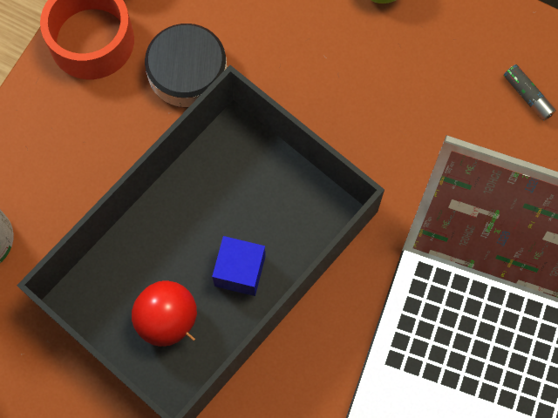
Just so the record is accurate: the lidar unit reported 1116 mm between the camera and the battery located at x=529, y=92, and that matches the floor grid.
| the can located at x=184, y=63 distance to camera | 1106 mm |
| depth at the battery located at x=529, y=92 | 1116 mm |
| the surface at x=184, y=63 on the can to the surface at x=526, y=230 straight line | 390 mm |
